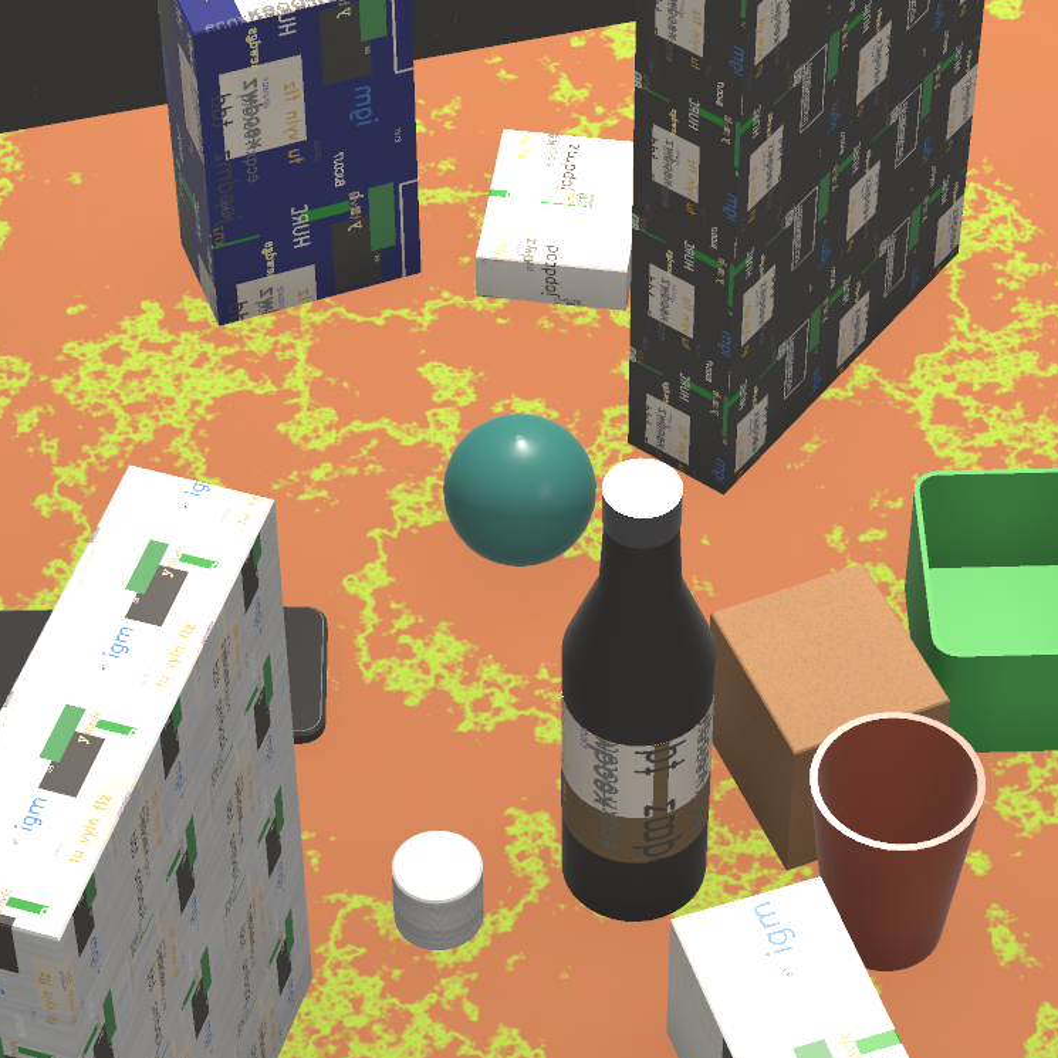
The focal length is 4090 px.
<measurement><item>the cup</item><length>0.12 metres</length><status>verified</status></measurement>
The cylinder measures 0.04 metres across.
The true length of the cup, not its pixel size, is 0.12 metres.
